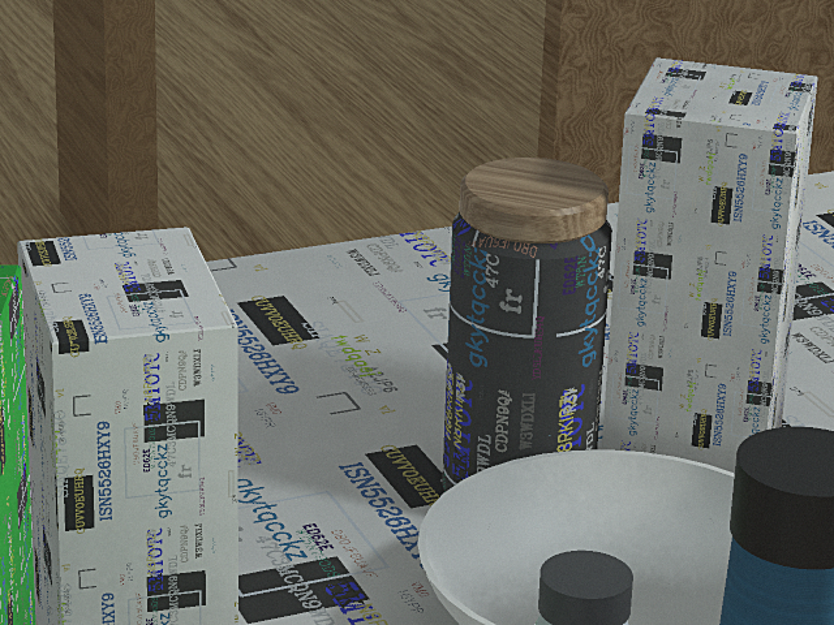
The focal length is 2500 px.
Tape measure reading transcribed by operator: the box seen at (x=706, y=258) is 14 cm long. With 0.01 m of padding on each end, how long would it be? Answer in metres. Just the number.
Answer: 0.16
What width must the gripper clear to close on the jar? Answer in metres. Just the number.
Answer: 0.055
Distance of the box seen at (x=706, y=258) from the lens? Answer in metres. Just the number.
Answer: 0.859
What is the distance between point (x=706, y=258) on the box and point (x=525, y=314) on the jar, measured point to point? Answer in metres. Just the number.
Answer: 0.065
